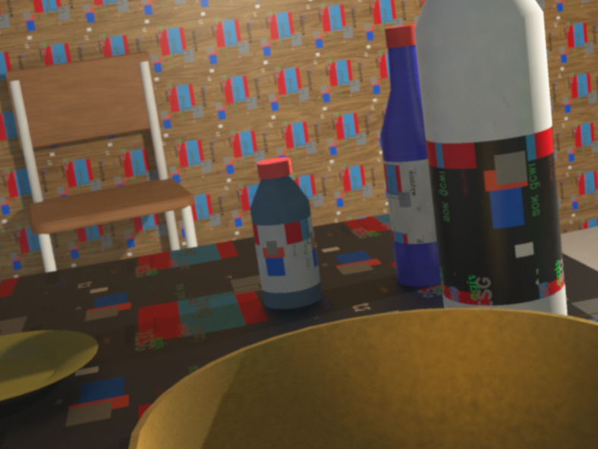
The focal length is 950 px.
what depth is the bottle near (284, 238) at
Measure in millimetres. 840
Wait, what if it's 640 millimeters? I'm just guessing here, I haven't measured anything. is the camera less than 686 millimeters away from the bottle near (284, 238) No
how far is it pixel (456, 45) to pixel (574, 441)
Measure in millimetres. 301
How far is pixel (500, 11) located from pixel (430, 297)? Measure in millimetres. 292
